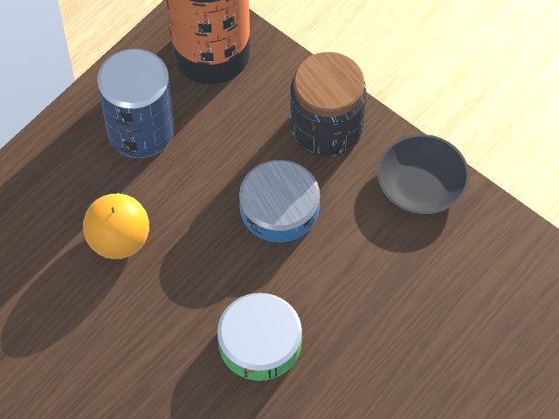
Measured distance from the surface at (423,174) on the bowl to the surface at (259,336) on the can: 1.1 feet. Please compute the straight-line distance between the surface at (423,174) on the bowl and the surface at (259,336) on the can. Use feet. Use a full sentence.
The distance from the surface at (423,174) on the bowl to the surface at (259,336) on the can is 1.1 feet.
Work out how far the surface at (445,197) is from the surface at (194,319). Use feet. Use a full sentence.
The 3D distance between the surface at (445,197) and the surface at (194,319) comes to 1.2 feet.
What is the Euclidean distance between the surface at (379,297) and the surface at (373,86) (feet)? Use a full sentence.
The segment joining the surface at (379,297) and the surface at (373,86) has a length of 4.5 feet.
